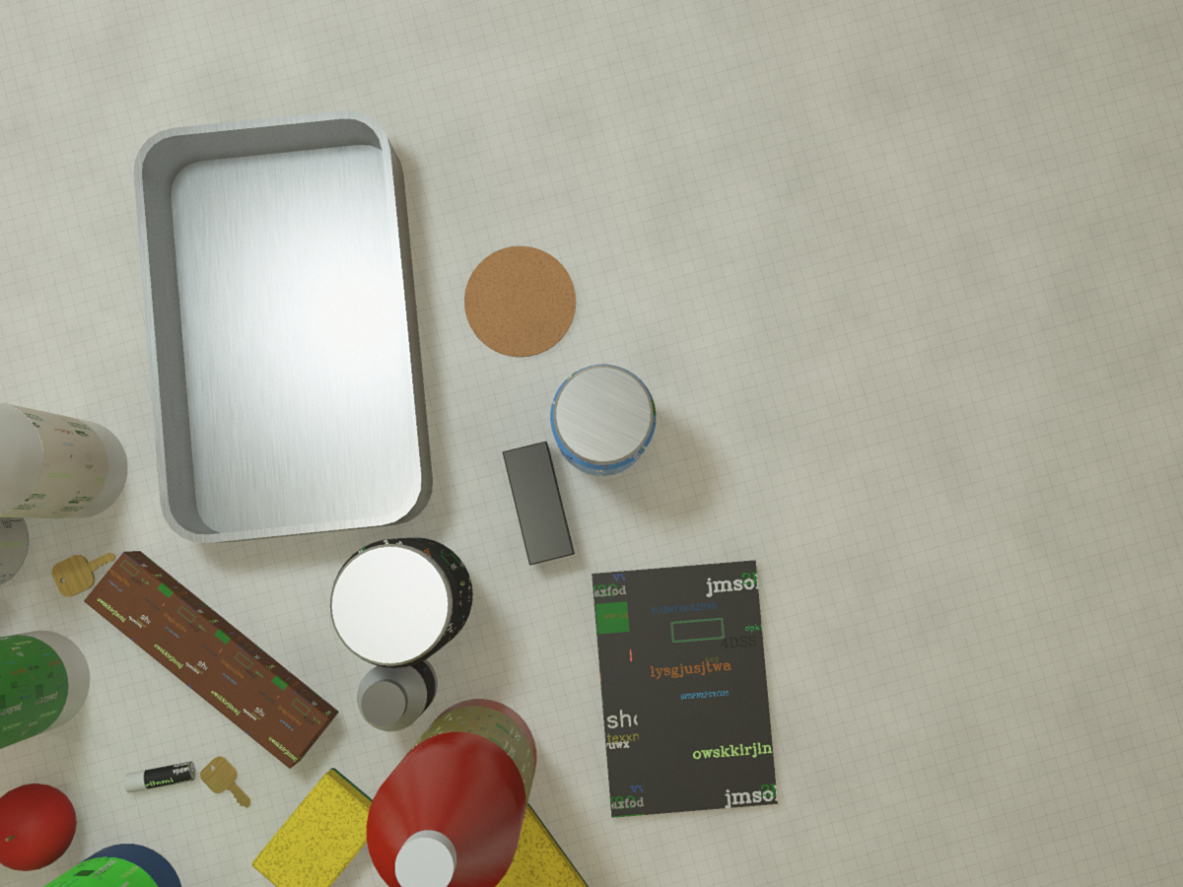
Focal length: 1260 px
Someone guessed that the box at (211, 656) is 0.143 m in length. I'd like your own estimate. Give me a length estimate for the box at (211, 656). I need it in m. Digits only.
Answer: 0.198
